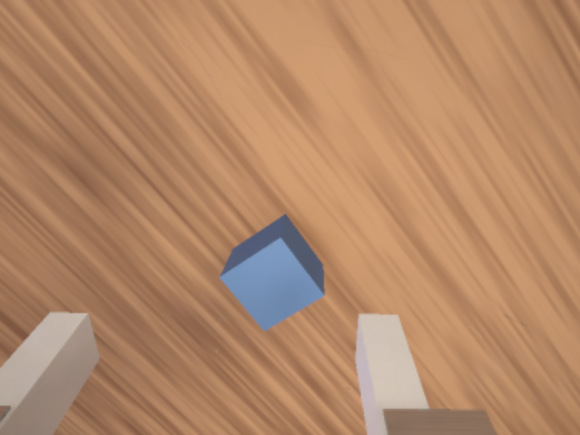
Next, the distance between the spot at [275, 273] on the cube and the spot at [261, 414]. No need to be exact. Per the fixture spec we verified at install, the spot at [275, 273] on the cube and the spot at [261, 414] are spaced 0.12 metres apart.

0.12 metres

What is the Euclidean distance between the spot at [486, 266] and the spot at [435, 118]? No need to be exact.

0.08 metres

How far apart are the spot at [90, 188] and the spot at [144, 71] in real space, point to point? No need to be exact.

0.07 metres

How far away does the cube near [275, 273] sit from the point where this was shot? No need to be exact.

0.2 metres

